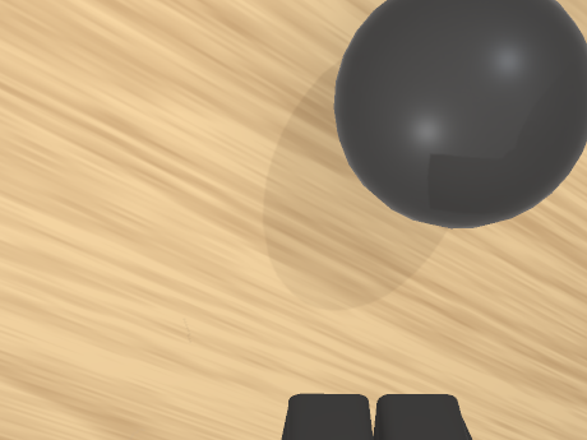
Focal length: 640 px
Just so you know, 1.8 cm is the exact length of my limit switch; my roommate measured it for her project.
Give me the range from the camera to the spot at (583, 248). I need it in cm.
20.3
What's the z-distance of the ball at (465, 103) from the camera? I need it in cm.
11.8
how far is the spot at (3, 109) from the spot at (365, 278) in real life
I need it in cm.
10.6
